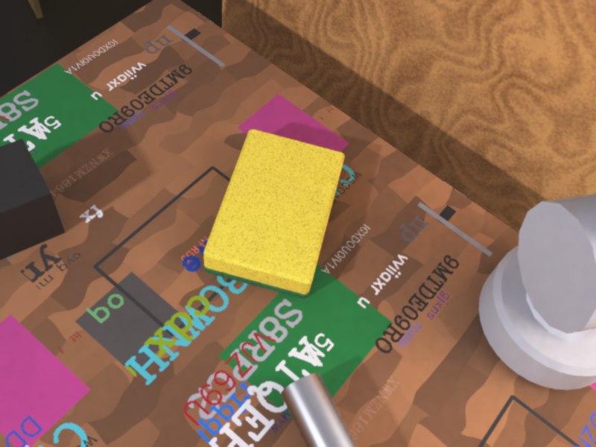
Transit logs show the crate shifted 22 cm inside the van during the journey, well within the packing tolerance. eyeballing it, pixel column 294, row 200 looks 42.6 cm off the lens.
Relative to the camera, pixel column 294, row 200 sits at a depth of 46.3 cm.
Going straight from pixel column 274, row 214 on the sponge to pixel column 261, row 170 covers 3.8 cm.
